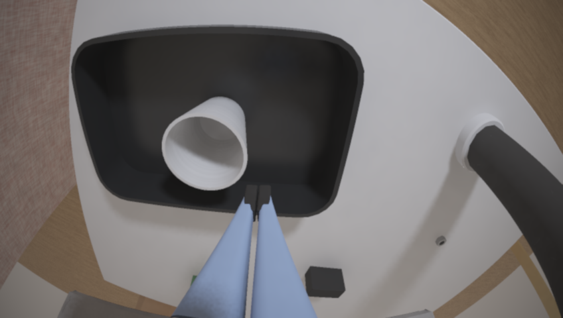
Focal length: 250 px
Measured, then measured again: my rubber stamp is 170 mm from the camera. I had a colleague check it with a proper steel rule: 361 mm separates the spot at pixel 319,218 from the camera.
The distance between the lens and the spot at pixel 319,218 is 361 mm.
